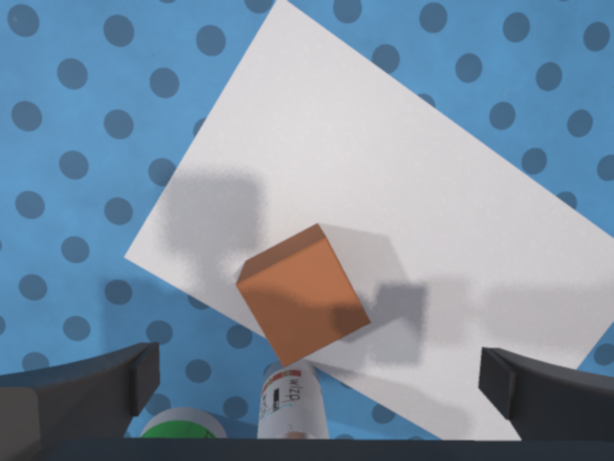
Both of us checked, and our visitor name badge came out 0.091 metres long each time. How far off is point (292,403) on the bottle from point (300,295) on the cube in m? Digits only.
0.069
